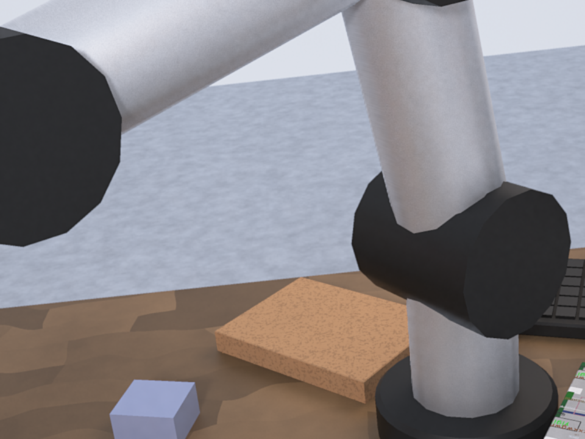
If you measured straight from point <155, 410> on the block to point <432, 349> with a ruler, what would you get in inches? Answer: 8.6
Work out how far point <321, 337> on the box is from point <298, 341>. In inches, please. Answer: 0.8
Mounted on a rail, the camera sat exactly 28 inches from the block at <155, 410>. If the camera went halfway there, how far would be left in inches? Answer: 14
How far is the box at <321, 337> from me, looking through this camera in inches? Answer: 31.5
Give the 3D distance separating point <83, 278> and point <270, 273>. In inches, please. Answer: 23.7
